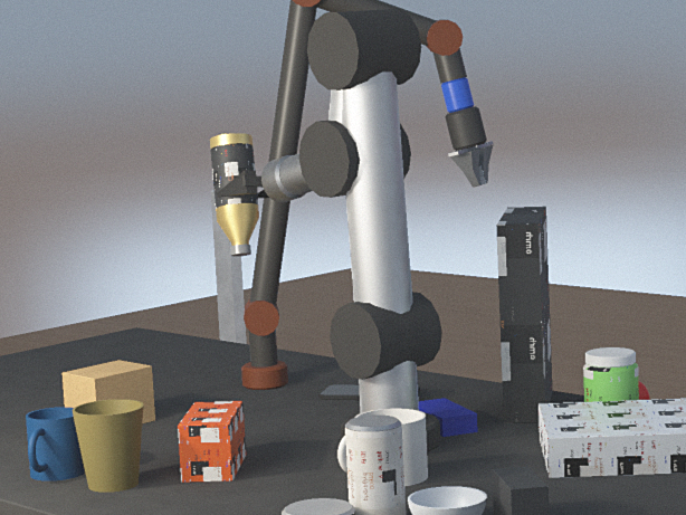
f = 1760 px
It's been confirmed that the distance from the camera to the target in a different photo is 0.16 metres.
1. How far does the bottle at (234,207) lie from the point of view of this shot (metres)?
Its depth is about 2.58 metres.
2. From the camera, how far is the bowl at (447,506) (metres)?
Roughly 2.07 metres.
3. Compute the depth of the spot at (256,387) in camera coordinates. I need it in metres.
Depth: 2.81 metres.
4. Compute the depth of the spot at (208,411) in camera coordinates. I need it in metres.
Looks like 2.34 metres.
